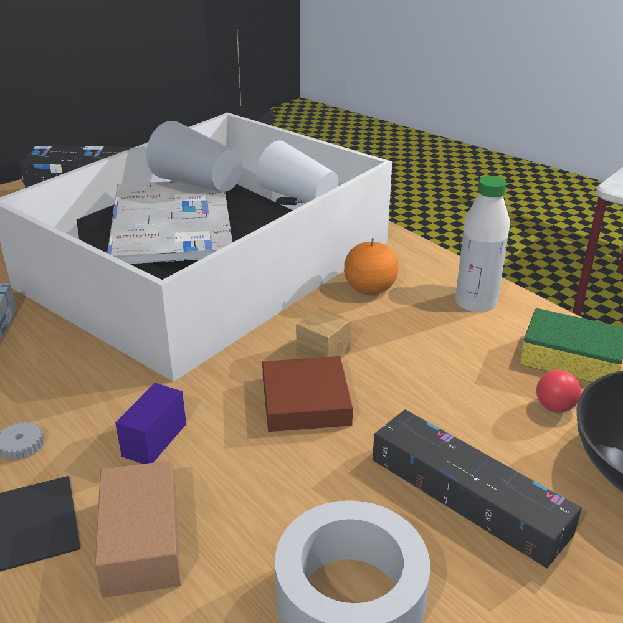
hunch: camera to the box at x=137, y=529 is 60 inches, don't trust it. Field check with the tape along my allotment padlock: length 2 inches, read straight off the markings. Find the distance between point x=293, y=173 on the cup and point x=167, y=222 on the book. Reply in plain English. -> That's roughly 6.8 inches.
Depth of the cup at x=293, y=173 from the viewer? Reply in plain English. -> Around 38.8 inches.
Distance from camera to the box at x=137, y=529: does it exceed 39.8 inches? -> No.
